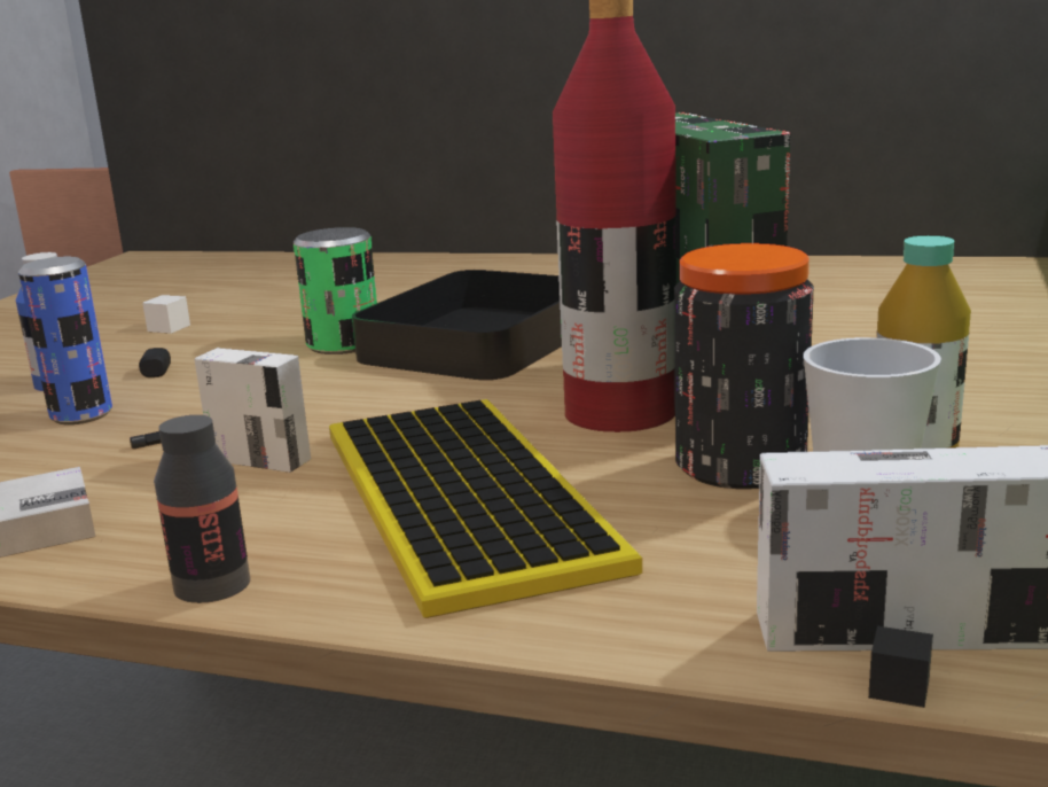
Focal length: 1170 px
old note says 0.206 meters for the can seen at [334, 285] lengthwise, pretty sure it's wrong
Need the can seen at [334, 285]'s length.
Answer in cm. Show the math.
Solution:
Depth ≈ 112.0 cm
Edges: (330, 228), (343, 353)
Span in pixels = √((343 − 330)² + (353 − 228)²) = 126 px
Physical span = depth × span in pixels ÷ focal length = 112.0 × 126 ÷ 1170 = 12.1 cm
